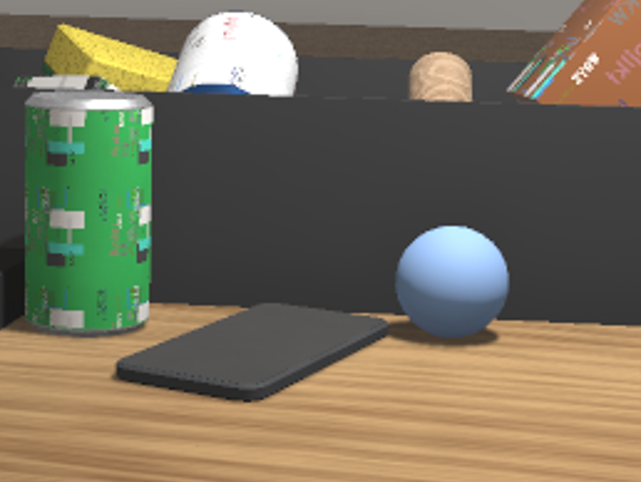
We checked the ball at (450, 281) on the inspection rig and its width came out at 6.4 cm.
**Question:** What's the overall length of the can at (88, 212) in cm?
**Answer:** 14.3 cm.

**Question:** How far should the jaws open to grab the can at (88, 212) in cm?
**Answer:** 7.3 cm

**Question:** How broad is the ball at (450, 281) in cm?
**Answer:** You said it's 6.4 cm.

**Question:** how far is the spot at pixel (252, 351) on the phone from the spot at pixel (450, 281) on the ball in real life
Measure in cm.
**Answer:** Straight line: 13.2 cm.

